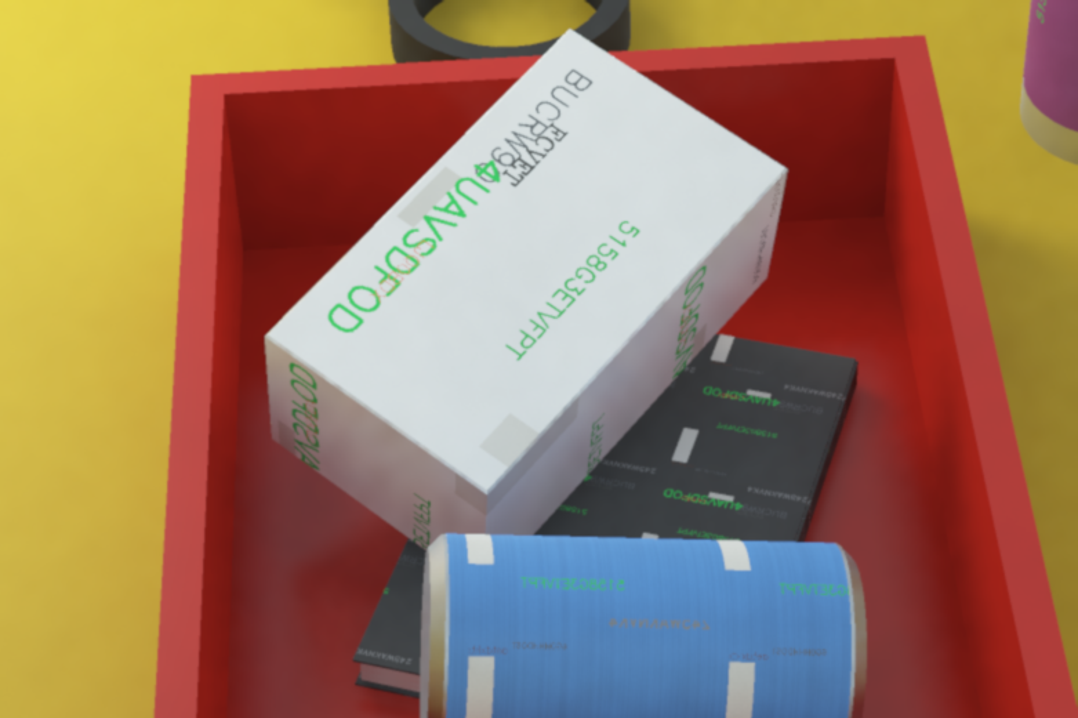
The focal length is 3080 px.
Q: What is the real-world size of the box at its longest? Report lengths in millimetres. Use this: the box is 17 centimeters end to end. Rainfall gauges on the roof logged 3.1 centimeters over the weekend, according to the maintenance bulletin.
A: 170 millimeters
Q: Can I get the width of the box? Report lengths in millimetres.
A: 108 millimeters
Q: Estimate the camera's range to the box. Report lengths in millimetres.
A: 977 millimeters
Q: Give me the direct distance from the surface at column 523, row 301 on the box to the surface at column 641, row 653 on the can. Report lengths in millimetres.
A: 159 millimeters
